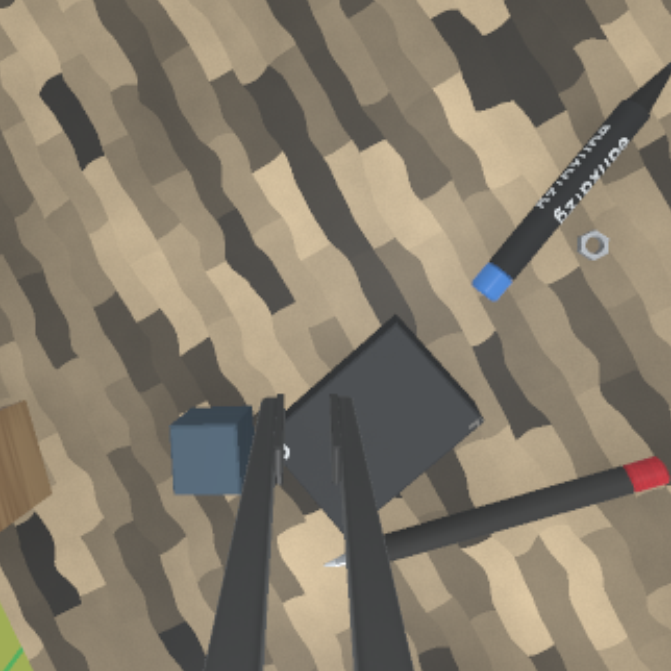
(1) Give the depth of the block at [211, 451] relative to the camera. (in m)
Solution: 0.217
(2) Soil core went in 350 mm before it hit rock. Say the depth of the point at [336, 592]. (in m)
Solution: 0.249
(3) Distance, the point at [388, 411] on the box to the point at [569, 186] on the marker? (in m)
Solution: 0.104
